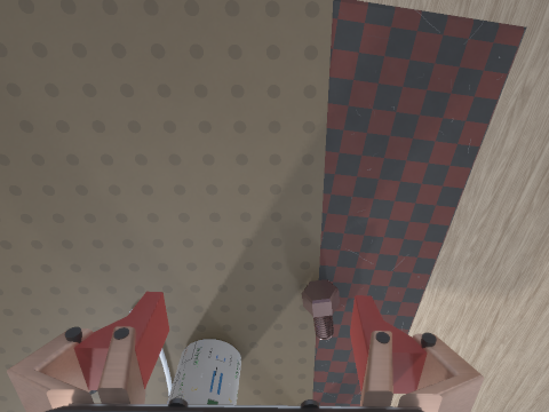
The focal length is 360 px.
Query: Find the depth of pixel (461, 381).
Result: Around 10 cm.
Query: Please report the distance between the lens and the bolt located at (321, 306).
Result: About 26.5 cm from the camera.
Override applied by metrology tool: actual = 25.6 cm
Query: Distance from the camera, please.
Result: 25.6 cm from the camera.
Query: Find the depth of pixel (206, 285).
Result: 28 cm.
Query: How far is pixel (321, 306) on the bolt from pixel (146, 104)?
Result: Straight line: 17.5 cm.
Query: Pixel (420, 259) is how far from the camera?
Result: 26.5 cm.
